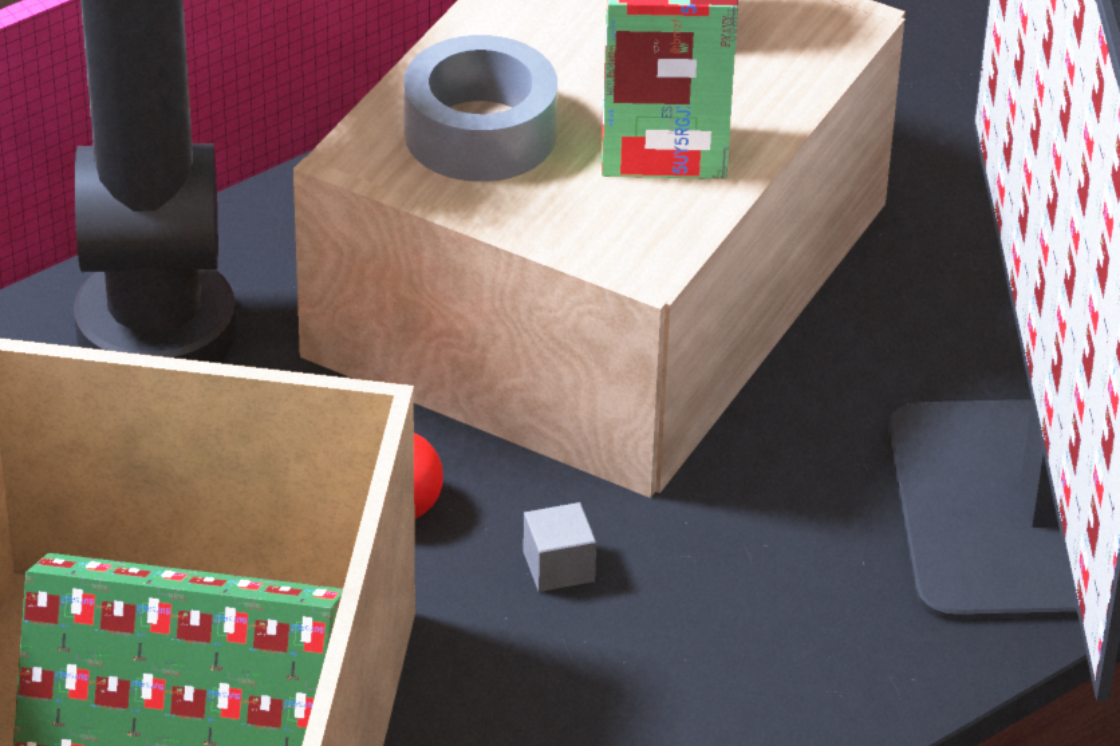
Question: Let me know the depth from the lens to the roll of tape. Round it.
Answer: 2.7 m

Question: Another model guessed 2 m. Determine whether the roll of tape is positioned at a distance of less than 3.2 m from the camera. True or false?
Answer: true

